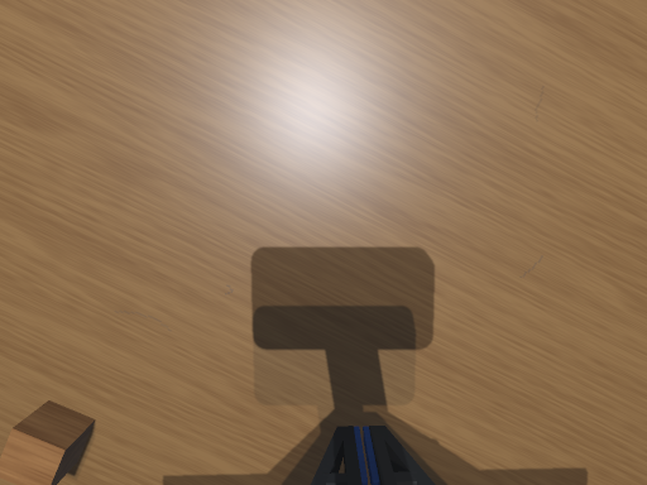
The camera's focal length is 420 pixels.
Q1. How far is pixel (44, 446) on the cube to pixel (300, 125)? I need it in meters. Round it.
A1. 0.13

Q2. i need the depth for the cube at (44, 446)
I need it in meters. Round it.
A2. 0.13

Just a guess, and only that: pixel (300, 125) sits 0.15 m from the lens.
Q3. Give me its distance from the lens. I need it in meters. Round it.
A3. 0.14

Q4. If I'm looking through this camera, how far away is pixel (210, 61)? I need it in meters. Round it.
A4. 0.14

